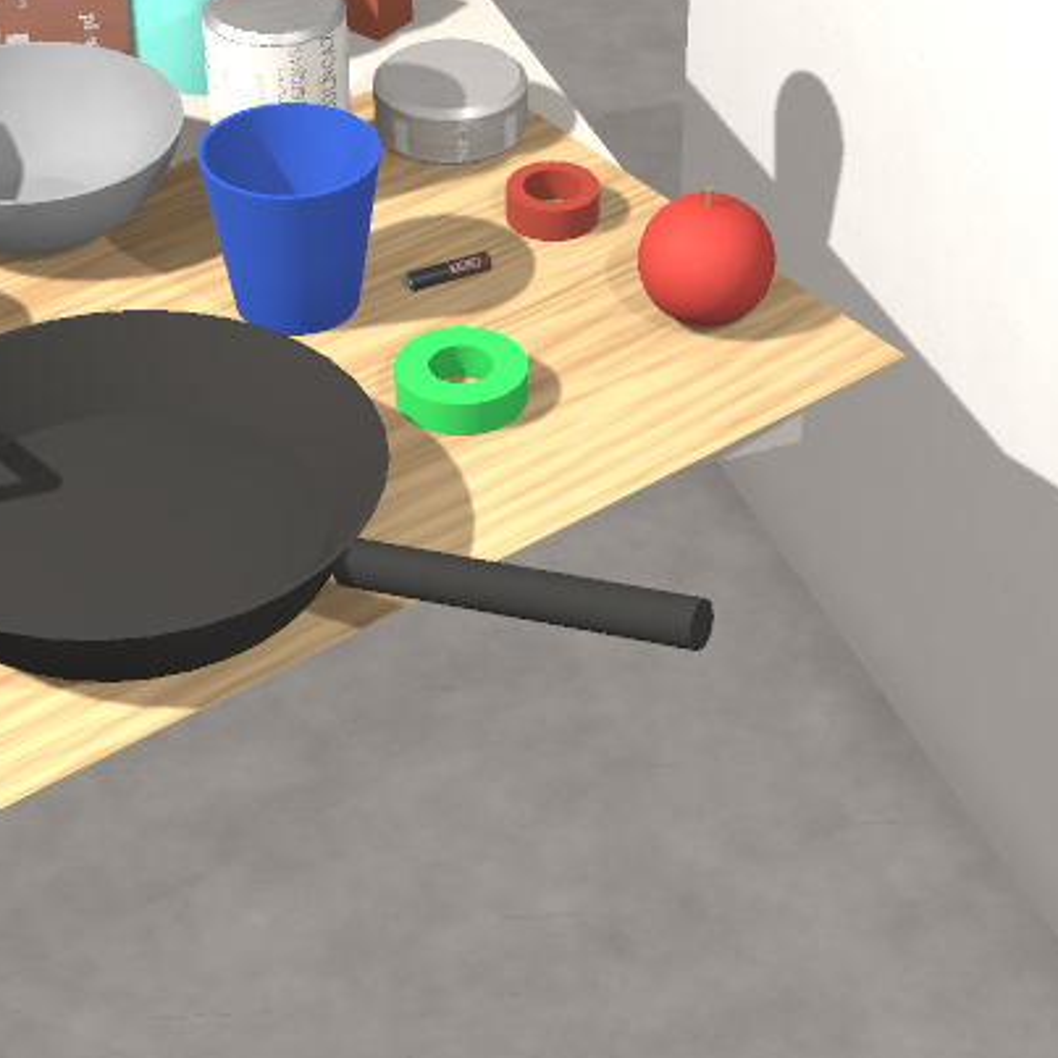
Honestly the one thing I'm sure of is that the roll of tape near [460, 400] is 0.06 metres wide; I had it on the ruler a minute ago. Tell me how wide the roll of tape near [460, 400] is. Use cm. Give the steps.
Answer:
True span = 6.0 cm (from the question)
So the width is 6.0 cm.
